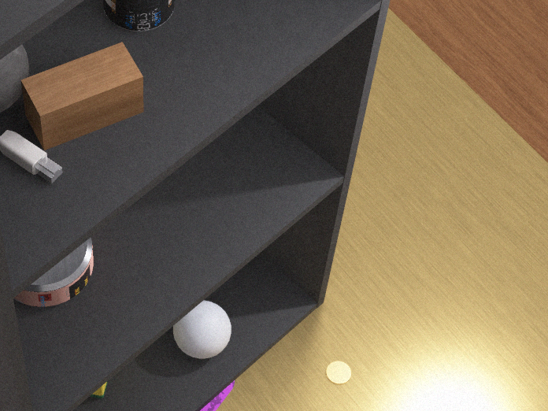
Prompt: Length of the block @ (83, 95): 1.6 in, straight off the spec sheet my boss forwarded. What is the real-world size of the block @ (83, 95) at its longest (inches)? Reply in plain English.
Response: The span of the block @ (83, 95) along its longest direction is 1.6 in.

